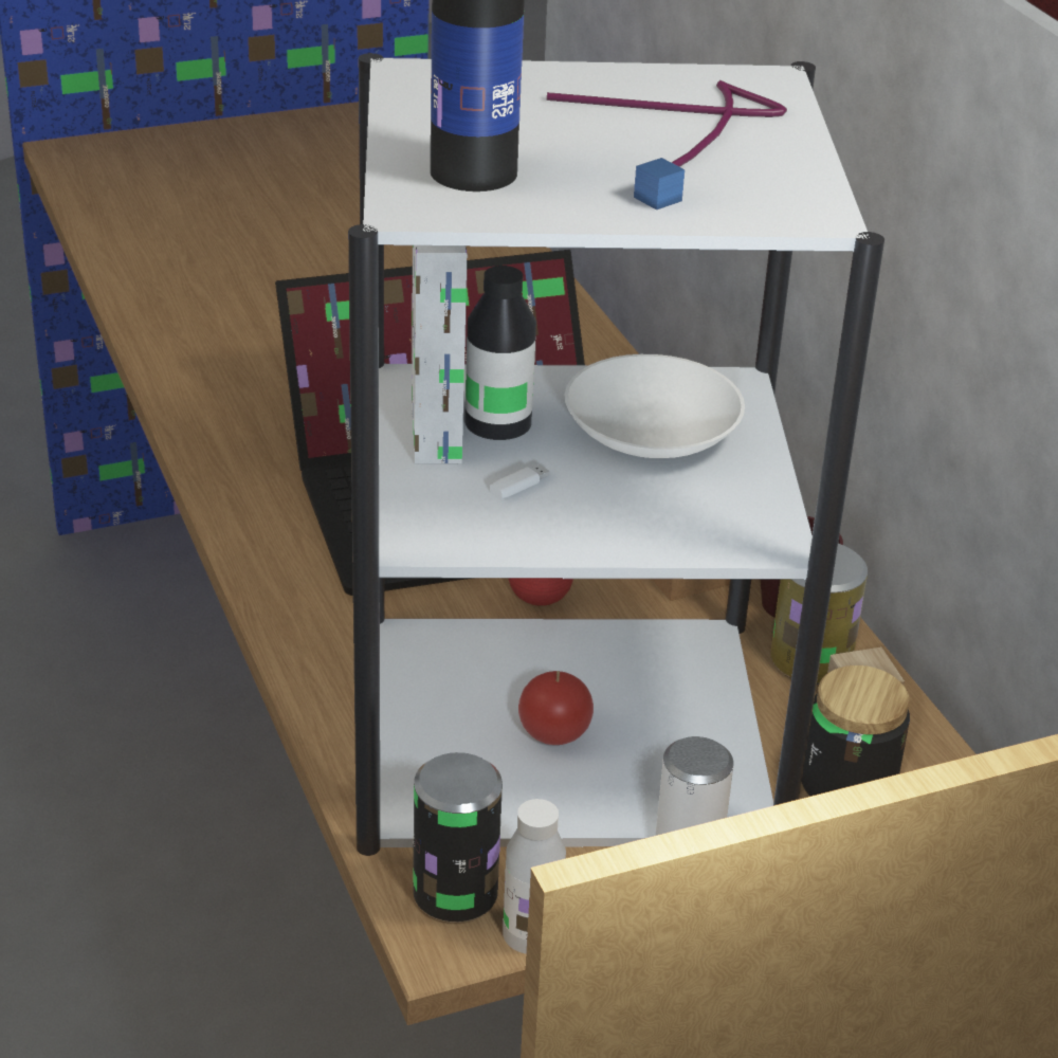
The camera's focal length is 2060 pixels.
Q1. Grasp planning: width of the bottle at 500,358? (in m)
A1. 0.05 meters.

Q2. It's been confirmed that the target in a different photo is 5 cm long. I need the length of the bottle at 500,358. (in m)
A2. 0.14 meters.

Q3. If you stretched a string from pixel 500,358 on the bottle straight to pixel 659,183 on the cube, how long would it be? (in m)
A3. 0.27 meters.

